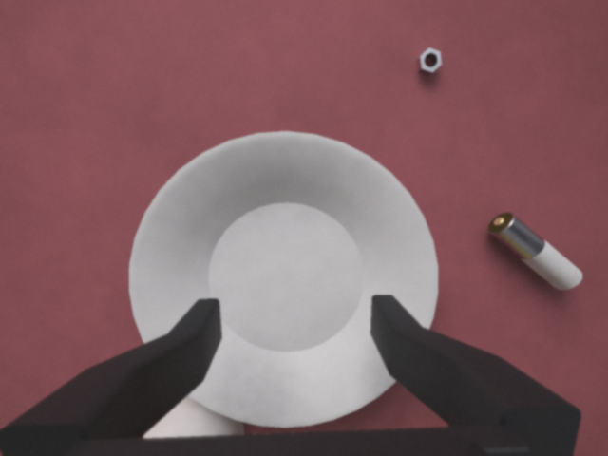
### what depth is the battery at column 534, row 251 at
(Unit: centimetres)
14.6 cm

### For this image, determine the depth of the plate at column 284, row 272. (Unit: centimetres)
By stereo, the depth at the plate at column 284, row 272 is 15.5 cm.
15.5 cm

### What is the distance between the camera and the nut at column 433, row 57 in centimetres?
14.1 cm

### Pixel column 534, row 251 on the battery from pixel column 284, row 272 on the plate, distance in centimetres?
12.6 cm

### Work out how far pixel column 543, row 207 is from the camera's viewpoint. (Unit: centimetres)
15.7 cm

